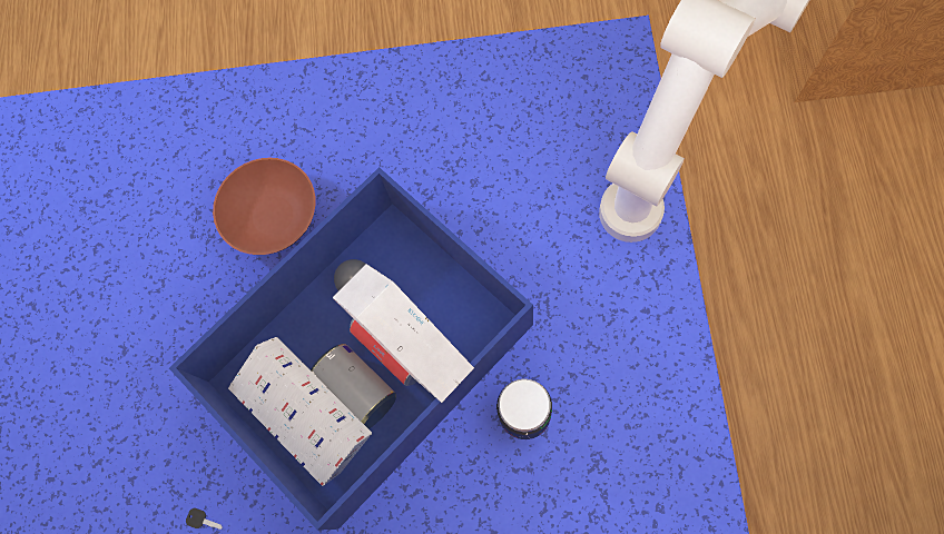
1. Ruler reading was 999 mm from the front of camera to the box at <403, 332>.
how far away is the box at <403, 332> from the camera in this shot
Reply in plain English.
The stated value is 999 mm.
